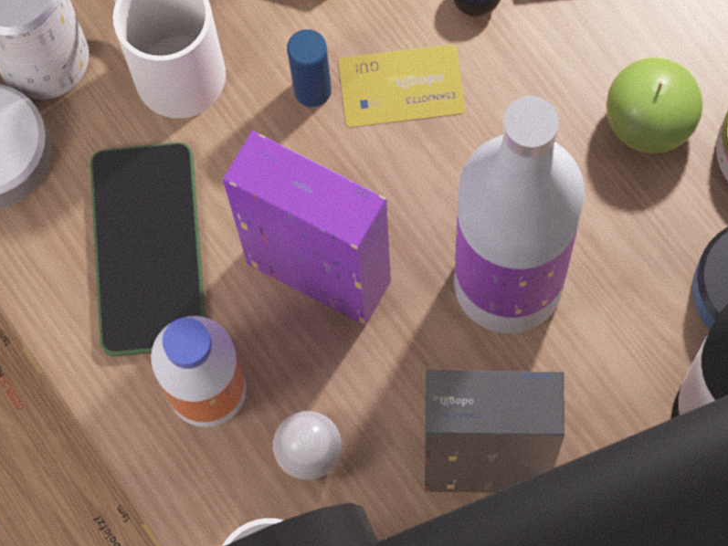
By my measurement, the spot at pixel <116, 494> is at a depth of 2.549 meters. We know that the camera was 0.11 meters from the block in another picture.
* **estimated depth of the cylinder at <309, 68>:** 1.661 meters
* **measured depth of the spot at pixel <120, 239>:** 1.705 meters
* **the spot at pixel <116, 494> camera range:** 2.549 meters
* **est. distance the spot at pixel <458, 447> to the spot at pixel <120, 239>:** 0.4 meters
